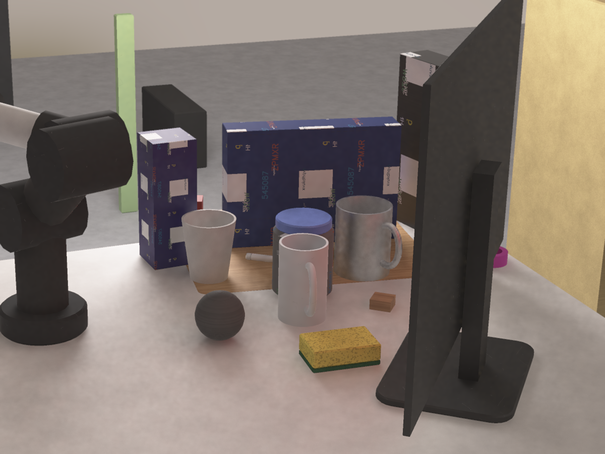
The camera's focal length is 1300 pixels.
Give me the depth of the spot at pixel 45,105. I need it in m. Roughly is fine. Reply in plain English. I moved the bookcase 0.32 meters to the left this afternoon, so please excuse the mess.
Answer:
The camera is separated from the spot at pixel 45,105 by 5.5 meters.
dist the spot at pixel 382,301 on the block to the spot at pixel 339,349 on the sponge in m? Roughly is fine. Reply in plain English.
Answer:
The direct distance between the spot at pixel 382,301 on the block and the spot at pixel 339,349 on the sponge works out to 0.2 meters.
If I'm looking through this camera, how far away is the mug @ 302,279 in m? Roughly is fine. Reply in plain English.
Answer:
In camera coordinates, the mug @ 302,279 has a depth of 1.8 meters.
